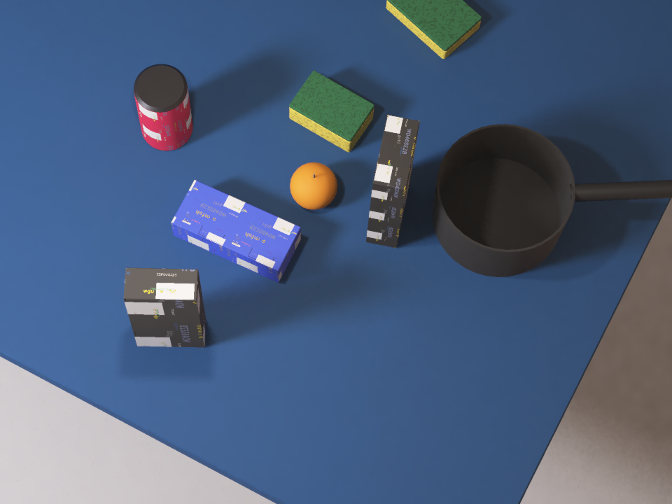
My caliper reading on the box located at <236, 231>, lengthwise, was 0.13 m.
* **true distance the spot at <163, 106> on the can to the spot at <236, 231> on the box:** 0.15 m
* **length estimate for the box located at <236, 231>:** 0.13 m
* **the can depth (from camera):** 1.71 m
